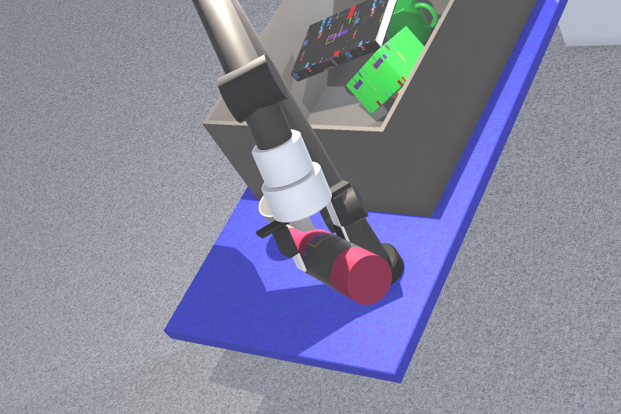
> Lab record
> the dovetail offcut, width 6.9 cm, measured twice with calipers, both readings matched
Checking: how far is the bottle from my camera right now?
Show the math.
True span ~ 5.7 cm
Edge pixels: (325, 283), (345, 241)
Span in the image = sqrt((345 - 325)**2 + (283 - 241)**2) = 47 px
Focal length ~ 1020 px
Depth = focal length * true span / span in the image = 1020 * 5.7 / 47 = 123.7 cm
